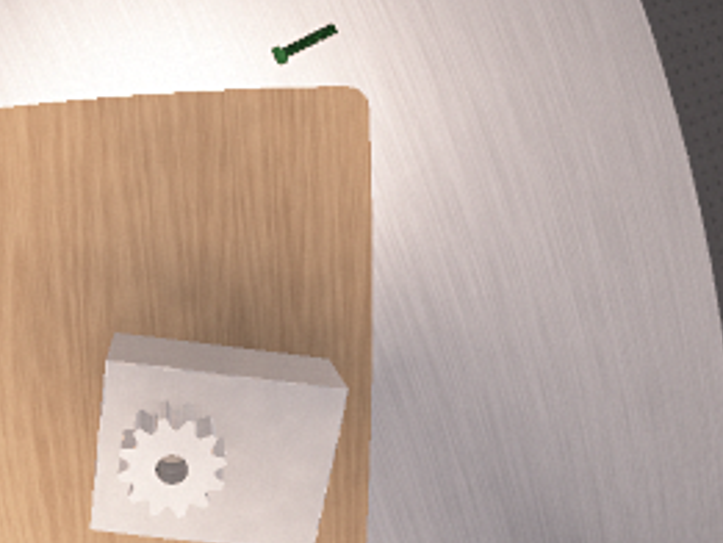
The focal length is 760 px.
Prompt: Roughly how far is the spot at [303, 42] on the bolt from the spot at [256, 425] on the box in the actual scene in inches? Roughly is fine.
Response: Approximately 7 inches.

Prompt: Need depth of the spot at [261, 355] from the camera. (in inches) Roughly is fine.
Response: Approximately 14 inches.

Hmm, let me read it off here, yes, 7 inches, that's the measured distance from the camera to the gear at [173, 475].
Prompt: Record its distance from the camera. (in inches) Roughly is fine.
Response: The depth is 7 inches.

